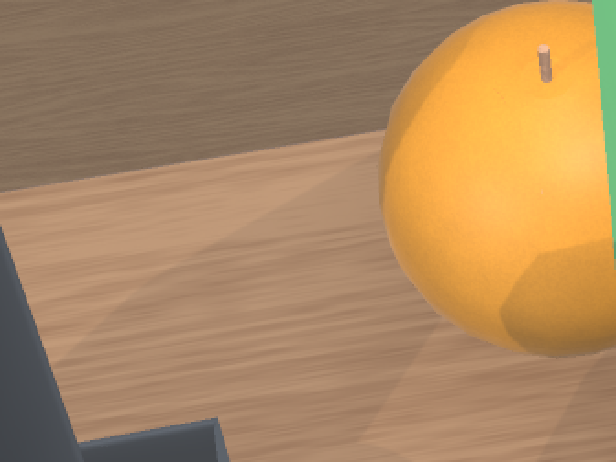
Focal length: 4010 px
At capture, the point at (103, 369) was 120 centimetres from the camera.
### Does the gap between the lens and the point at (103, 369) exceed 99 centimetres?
Yes.

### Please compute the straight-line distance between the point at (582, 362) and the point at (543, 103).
9.9 centimetres.

